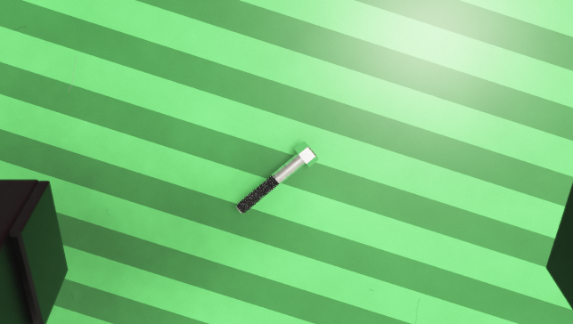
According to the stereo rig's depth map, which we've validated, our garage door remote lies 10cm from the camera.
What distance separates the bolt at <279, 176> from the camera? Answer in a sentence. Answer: The scene depth at the bolt at <279, 176> is 34.6cm.
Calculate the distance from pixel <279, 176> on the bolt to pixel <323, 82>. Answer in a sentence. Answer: Taking depth into account, pixel <279, 176> on the bolt and pixel <323, 82> are 6.2cm apart.
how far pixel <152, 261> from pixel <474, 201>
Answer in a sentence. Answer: A straight line from pixel <152, 261> to pixel <474, 201> would be 20cm long.
